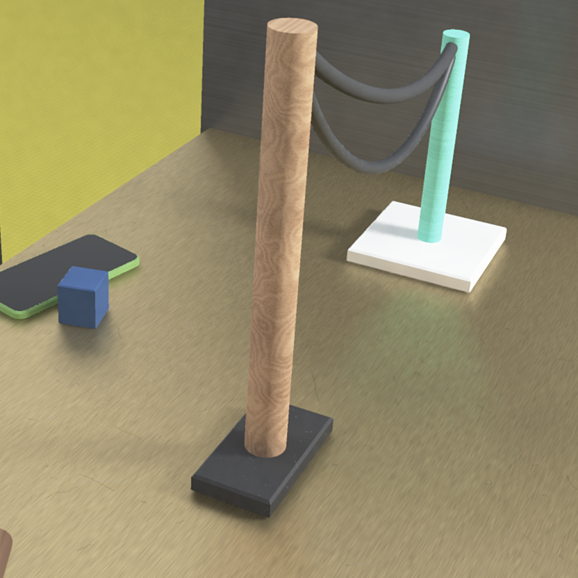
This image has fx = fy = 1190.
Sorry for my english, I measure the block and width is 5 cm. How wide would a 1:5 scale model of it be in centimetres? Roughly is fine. 1 cm
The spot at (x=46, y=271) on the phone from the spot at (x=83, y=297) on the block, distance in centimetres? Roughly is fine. About 11 cm
